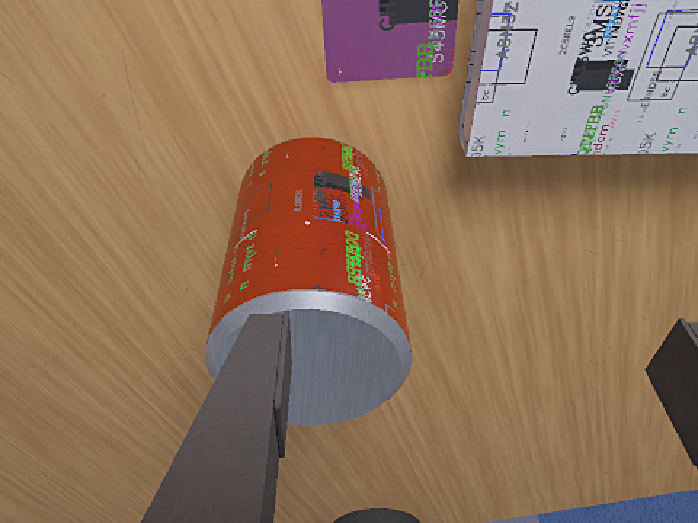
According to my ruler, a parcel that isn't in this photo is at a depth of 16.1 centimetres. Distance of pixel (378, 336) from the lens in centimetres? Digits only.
18
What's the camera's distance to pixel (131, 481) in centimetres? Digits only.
46
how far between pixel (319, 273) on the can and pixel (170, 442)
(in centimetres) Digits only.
30.9
